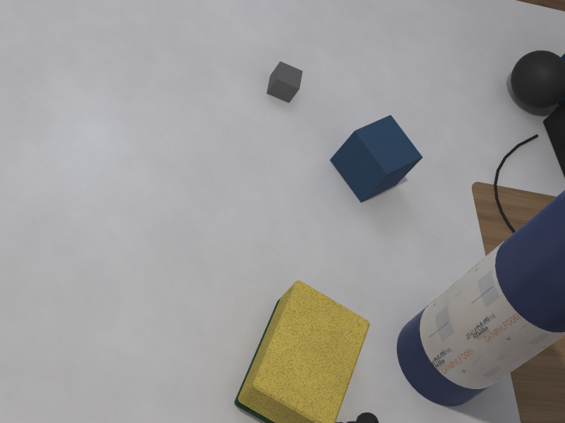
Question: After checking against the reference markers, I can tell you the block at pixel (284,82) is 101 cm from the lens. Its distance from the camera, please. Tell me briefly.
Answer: 101 cm from the camera.

